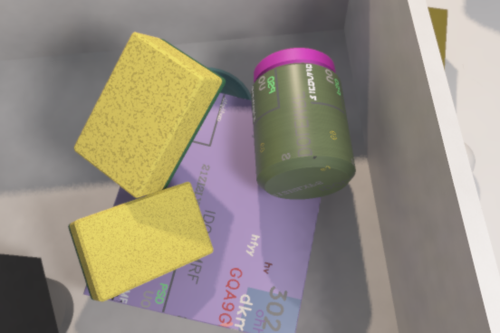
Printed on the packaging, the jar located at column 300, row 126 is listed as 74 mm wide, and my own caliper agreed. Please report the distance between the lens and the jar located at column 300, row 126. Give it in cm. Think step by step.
Real size = 7.4 cm (as stated)
Edge pixels: (253, 127), (347, 120)
Size in pixels = √((347 - 253)² + (127 - 120)²) = 94 px
Focal length ≈ 510 px
Distance from the camera = focal length × real size / size in pixels = 510 × 7.4 / 94 = 40.1 cm
